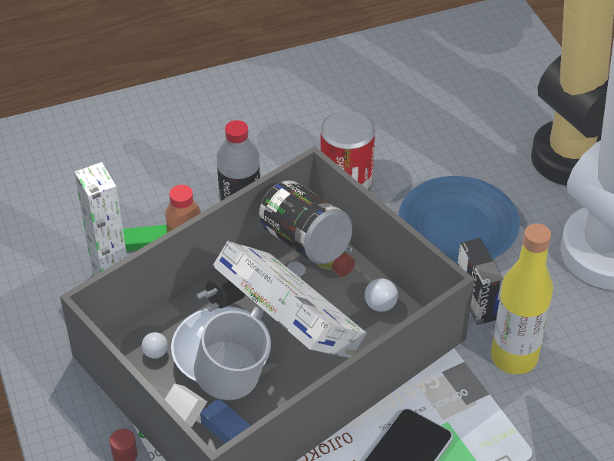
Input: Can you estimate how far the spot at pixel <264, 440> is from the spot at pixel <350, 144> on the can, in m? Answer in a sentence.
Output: It comes to 0.47 metres.
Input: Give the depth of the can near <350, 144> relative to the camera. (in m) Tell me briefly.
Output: Maybe 1.81 metres.
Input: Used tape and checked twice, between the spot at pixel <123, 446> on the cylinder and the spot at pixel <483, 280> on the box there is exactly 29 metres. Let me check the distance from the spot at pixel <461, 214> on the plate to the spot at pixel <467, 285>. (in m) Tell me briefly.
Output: 0.25 metres
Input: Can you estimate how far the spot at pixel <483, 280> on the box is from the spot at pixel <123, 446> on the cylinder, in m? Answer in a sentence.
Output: I think there's been a mix-up: it looks like 0.49 metres, not 29 metres.
